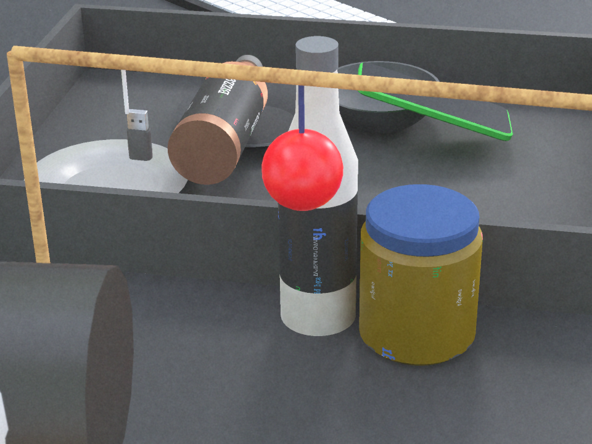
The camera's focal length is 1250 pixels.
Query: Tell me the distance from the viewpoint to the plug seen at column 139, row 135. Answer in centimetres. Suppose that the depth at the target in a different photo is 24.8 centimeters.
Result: About 77.3 centimeters.
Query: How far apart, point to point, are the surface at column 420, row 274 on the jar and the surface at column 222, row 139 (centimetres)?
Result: About 28.7 centimeters.
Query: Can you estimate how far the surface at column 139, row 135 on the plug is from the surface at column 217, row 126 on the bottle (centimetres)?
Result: About 32.9 centimeters.
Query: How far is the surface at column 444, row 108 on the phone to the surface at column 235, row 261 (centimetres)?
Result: About 28.4 centimeters.
